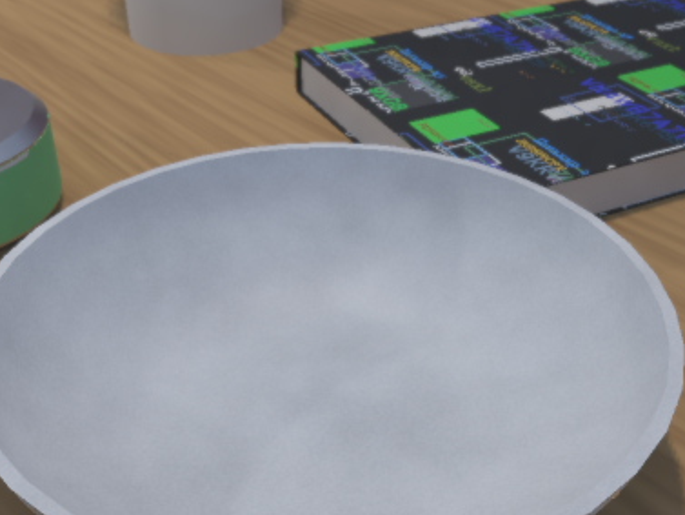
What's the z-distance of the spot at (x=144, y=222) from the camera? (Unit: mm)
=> 265 mm
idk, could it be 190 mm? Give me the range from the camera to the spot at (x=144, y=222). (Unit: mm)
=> 265 mm
